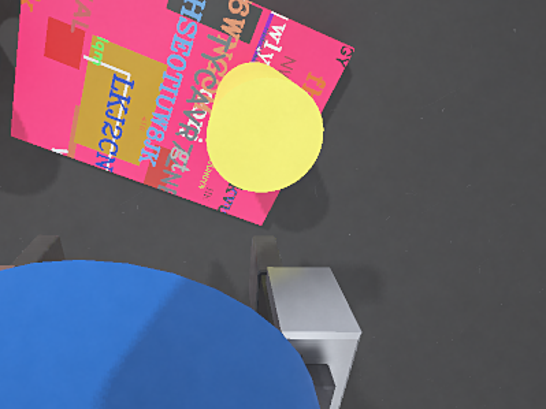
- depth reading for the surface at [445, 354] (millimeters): 363
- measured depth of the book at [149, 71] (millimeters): 184
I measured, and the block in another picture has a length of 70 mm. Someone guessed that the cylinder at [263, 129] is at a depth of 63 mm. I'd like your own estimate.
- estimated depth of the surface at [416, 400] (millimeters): 395
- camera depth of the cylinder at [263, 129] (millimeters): 126
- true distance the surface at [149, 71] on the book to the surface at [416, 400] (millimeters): 429
